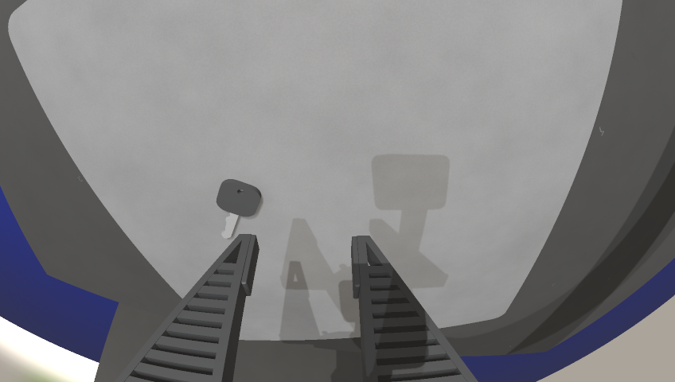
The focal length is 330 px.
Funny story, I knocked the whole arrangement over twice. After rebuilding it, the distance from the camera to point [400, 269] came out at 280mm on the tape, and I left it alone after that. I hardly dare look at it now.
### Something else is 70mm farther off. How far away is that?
350mm

